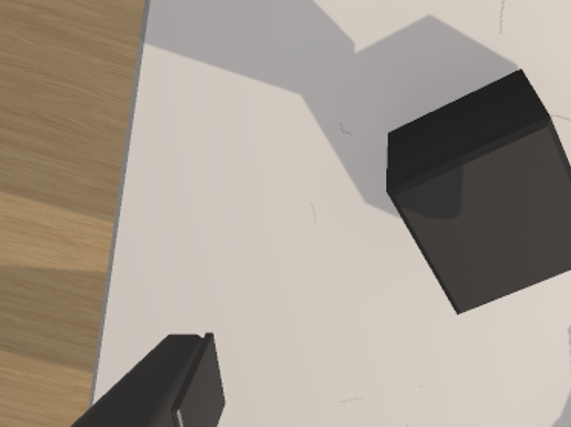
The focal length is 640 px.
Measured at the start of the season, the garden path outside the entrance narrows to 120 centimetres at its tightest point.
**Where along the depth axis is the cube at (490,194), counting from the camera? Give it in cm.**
That's 13.5 centimetres.

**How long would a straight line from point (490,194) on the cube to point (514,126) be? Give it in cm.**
About 1.5 centimetres, straight-line.

